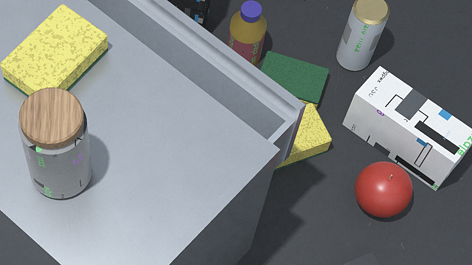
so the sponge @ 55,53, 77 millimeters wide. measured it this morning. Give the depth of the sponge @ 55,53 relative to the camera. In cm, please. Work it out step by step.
True size ≈ 7.7 cm (as stated)
Endpoints: (31, 32), (78, 79)
Size in pixels = √((78 - 31)² + (79 - 32)²) = 66 px
Focal length ≈ 940 px
Distance from the camera = focal length · true size / size in pixels = 940 · 7.7 / 66 = 109.7 cm
